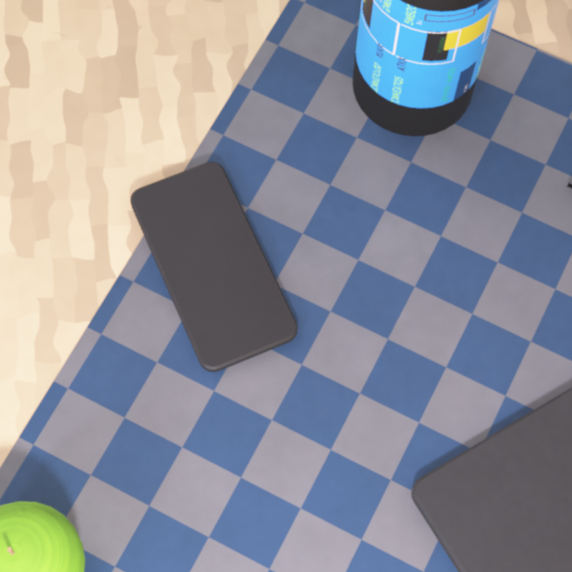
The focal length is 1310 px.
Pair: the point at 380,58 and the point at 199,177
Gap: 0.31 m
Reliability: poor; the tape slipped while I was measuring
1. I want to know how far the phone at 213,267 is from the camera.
Approximately 0.884 m.
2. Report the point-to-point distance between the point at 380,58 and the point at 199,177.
Approximately 0.151 m.
